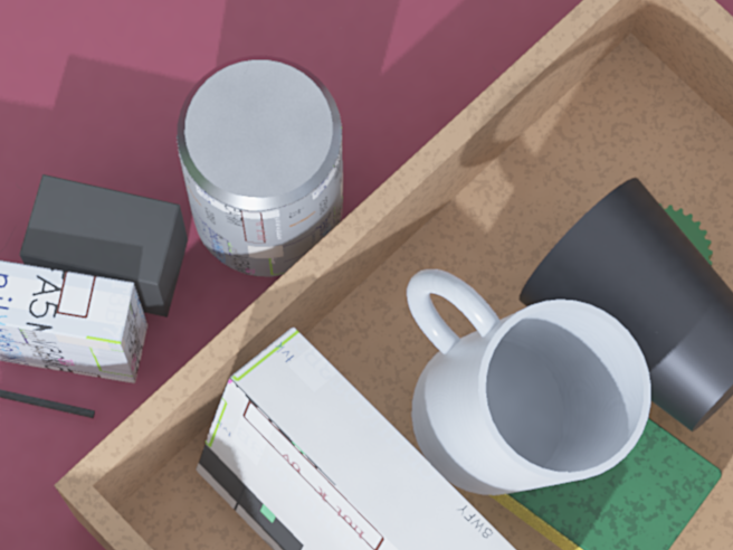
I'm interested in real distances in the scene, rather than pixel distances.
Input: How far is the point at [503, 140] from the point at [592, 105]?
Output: around 5.7 centimeters
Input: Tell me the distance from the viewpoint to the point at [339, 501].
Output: around 94.2 centimeters
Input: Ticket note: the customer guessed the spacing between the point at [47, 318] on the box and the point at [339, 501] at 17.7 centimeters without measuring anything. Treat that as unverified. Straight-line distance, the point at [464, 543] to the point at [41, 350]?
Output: around 22.9 centimeters
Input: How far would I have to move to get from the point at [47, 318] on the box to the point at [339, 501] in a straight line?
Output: around 16.3 centimeters
